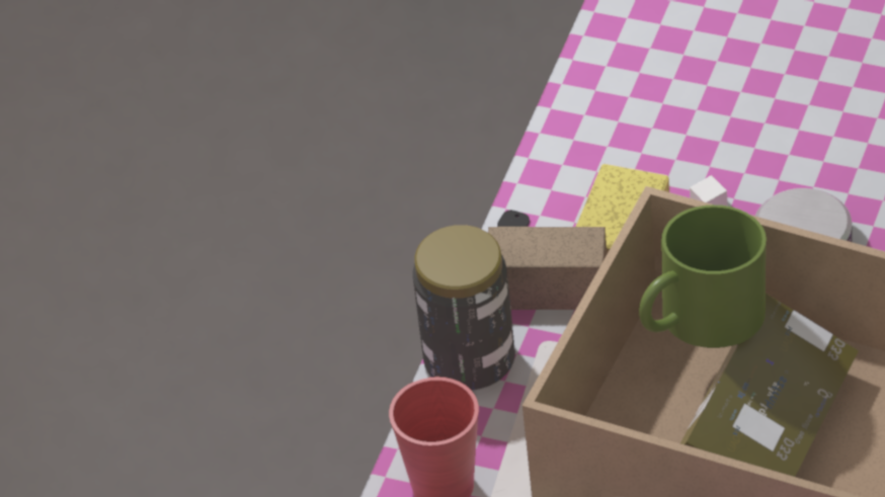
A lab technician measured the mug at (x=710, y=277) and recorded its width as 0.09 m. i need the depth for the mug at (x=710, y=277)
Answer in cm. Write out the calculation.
Physical span ~ 9.0 cm, as given
Opposite edges: (662, 260), (764, 292)
Span in pixels = sqrt((764 - 662)**2 + (292 - 260)**2) = 107 px
Focal length ~ 4580 px
Depth = focal length * physical span / span in pixels = 4580 * 9.0 / 107 = 385.2 cm
